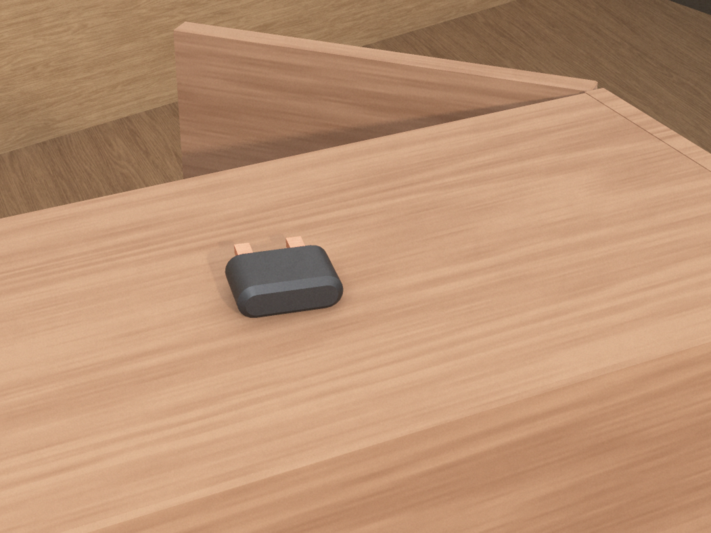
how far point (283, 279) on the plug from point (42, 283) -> 10.3 centimeters
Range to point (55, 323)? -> 59.7 centimeters
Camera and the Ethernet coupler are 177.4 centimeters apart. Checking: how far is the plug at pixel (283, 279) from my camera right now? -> 59.6 centimeters
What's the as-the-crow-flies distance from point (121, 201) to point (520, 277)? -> 18.7 centimeters
